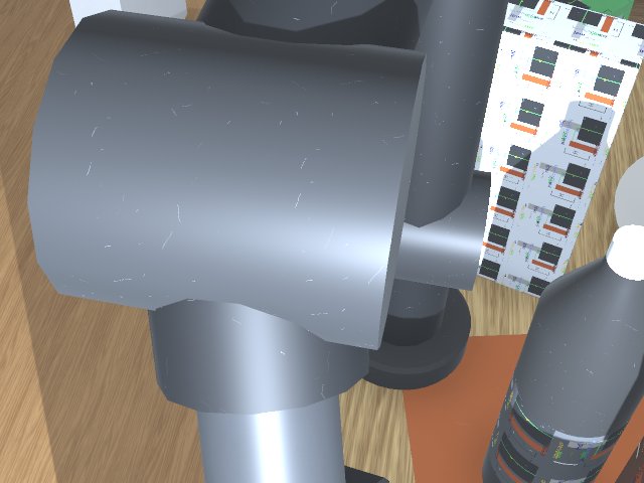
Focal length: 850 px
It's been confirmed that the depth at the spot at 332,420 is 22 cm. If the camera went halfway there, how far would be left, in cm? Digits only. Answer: 11
